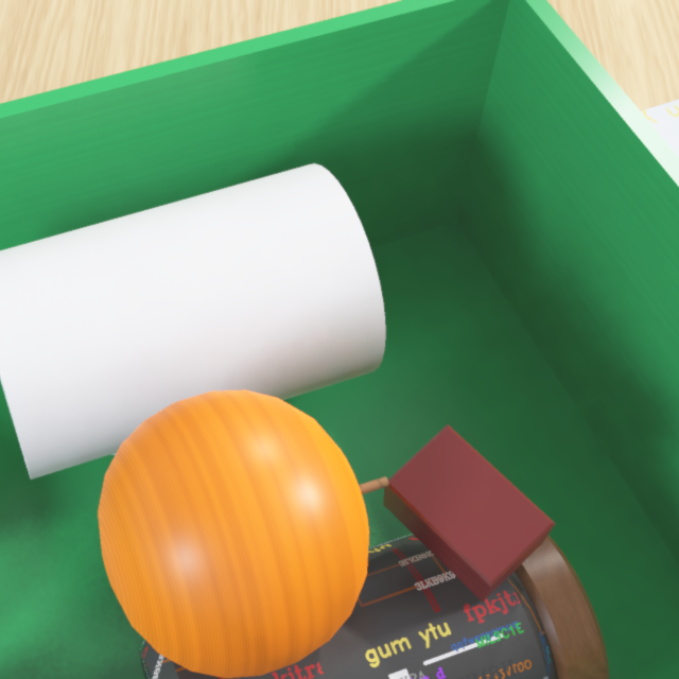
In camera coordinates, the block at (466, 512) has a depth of 0.29m.
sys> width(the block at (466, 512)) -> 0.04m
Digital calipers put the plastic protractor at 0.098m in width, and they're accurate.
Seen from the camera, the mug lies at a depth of 0.35m.
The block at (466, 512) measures 0.04m across.
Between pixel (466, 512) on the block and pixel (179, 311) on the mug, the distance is 0.1m.
